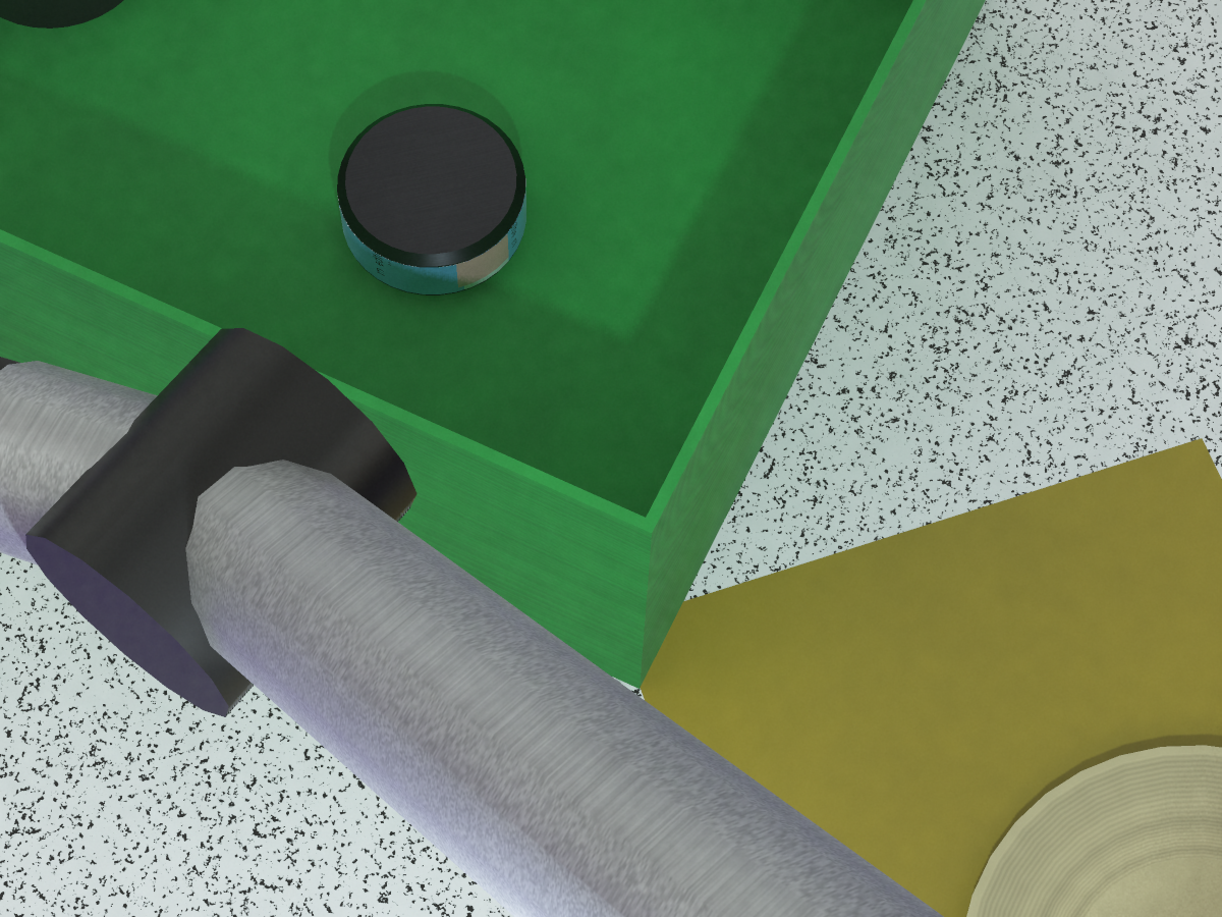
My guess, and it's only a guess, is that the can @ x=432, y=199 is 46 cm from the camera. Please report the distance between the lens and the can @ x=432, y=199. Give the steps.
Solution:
Physical size ≈ 8.4 cm
Edge pixels: (338, 199), (525, 199)
Size in pixels = 525 − 338 = 187 px
Focal length ≈ 2510 px
Distance = focal length × physical size ÷ size in pixels = 2510 × 8.4 ÷ 187 = 112.7 cm
